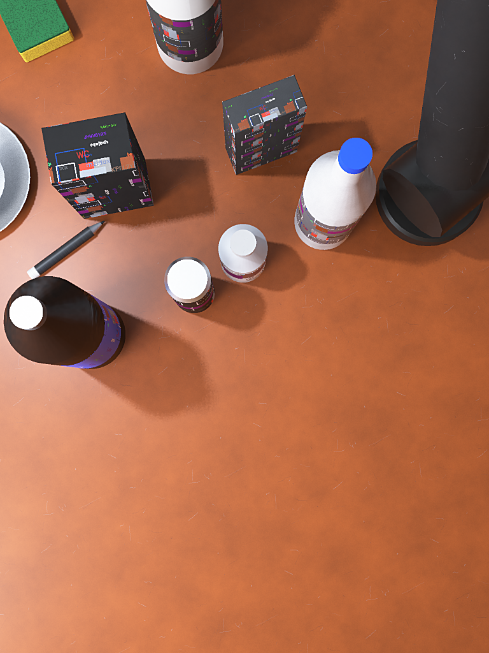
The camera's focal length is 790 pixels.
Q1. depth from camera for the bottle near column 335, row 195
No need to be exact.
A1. approx. 81 cm

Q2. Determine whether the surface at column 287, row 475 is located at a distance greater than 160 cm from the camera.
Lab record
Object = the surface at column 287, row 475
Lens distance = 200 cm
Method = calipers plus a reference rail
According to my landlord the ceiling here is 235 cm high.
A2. yes

